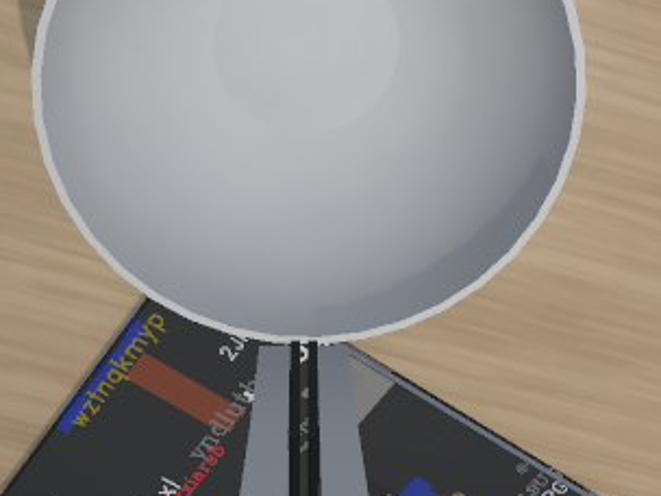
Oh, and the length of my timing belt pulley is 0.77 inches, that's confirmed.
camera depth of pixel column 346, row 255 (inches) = 16
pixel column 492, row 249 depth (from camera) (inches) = 15
